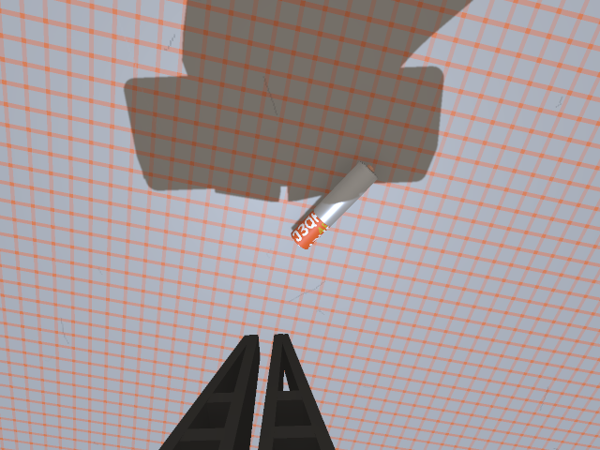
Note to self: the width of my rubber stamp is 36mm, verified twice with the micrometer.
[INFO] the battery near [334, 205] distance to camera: 152mm
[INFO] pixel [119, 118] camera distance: 150mm
